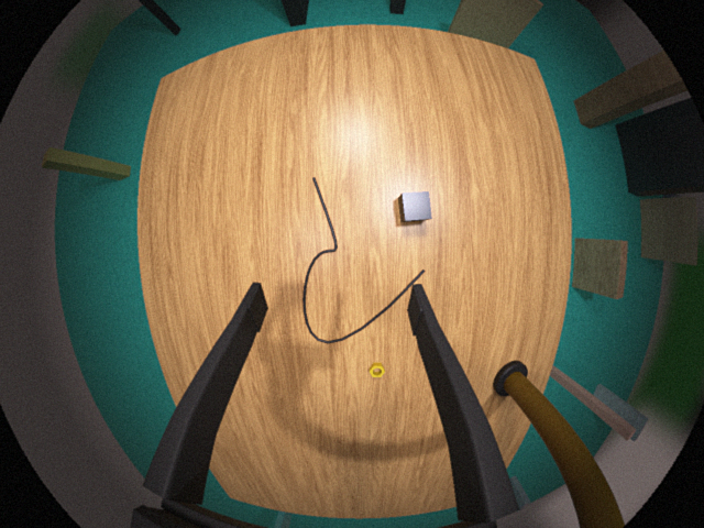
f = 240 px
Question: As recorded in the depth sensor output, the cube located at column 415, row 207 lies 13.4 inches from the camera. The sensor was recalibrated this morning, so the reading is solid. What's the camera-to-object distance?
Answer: 13.4 inches.

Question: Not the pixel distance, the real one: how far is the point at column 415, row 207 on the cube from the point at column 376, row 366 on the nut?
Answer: Approximately 11.2 inches.

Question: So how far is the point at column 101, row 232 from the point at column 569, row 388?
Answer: Approximately 147.6 inches.

